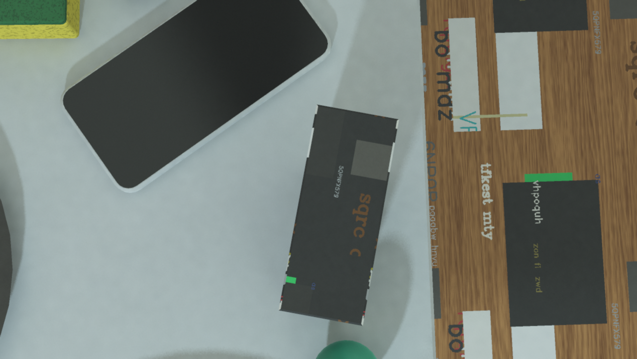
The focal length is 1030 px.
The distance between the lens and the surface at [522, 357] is 1.3 m.
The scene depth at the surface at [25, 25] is 0.6 m.
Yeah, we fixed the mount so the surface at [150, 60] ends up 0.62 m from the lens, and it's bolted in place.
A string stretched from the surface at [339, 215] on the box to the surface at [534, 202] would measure 0.92 m.
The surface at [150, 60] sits 0.62 m from the camera.
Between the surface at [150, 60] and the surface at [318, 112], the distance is 0.21 m.
